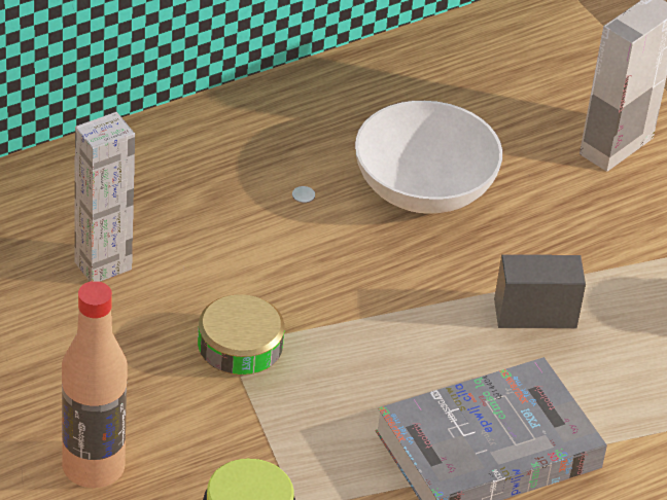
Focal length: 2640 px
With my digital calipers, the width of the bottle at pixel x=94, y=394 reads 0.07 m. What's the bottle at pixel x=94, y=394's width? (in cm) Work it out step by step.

Actual size ≈ 7.0 cm (given)
There's nothing to calculate: the width is 7.0 cm.
